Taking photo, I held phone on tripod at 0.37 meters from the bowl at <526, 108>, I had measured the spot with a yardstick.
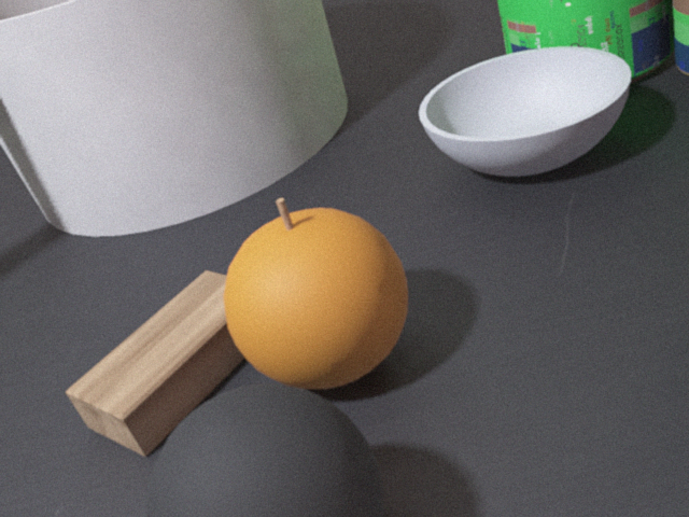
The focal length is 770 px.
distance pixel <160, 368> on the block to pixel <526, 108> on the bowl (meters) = 0.22
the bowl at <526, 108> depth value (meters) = 0.37
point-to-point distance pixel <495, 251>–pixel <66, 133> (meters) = 0.21
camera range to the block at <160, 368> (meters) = 0.26
